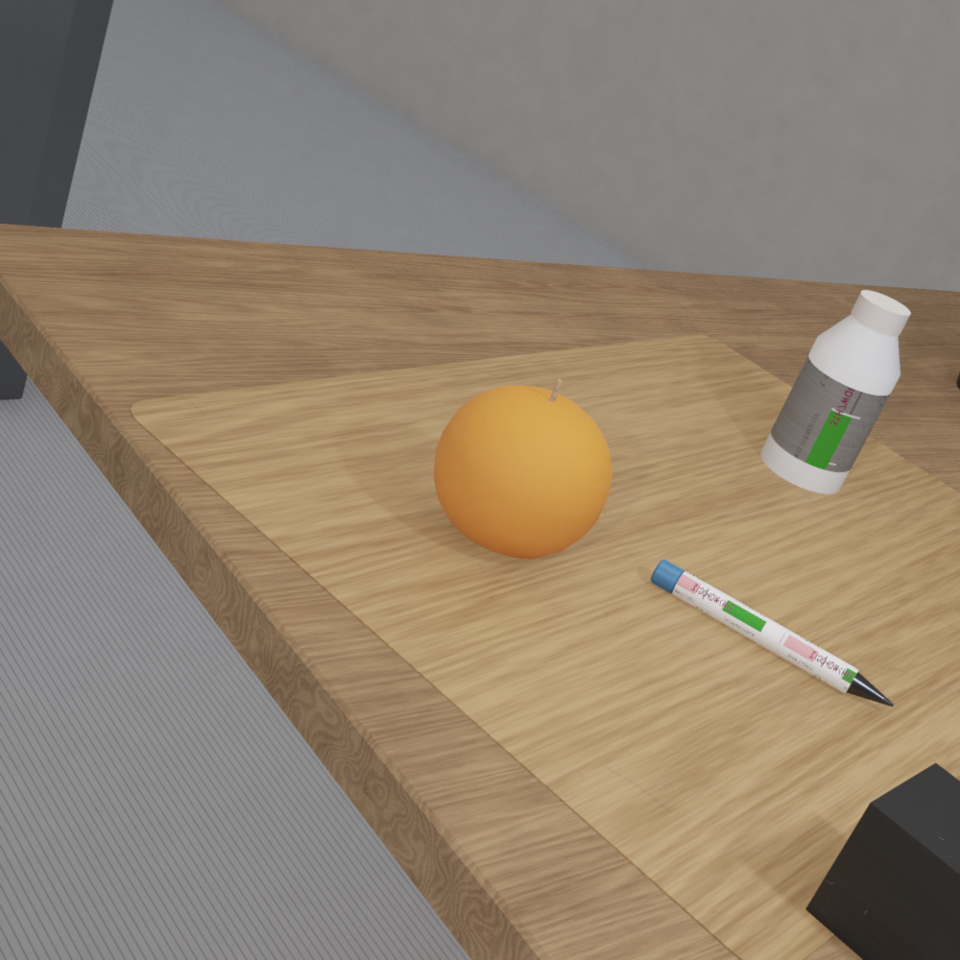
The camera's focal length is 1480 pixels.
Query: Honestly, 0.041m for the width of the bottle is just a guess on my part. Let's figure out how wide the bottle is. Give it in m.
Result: Close to 0.051m.
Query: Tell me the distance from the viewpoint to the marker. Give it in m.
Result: The marker sits about 0.671m away.
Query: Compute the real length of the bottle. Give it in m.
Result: It's 0.118m long.
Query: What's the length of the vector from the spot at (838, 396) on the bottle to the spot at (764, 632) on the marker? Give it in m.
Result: About 0.212m.
